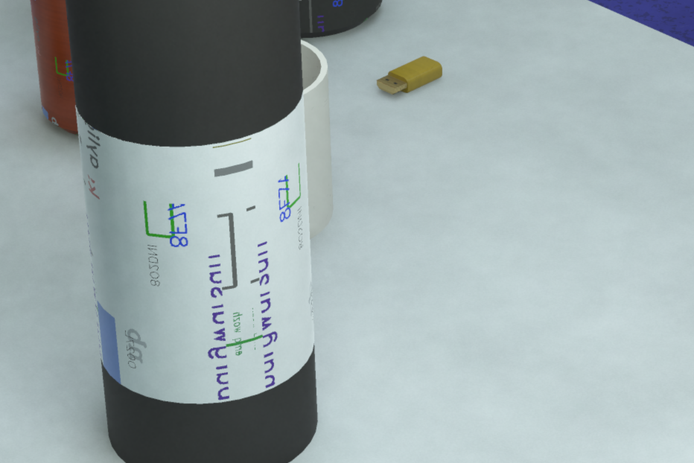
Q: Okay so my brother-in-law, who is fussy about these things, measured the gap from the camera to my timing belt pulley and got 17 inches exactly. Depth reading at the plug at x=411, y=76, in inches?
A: 49.5
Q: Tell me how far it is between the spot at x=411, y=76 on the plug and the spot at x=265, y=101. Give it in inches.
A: 14.7
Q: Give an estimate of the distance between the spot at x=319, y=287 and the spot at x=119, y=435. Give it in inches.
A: 6.1
